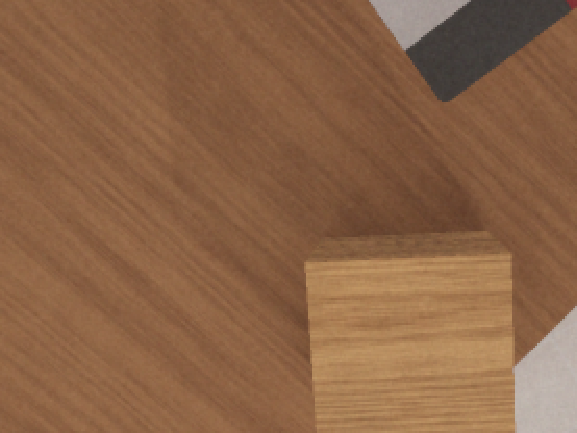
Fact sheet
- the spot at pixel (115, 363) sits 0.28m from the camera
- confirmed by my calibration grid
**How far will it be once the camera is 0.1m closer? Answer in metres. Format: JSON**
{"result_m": 0.18}

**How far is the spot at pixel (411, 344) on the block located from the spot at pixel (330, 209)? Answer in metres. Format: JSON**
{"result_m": 0.069}

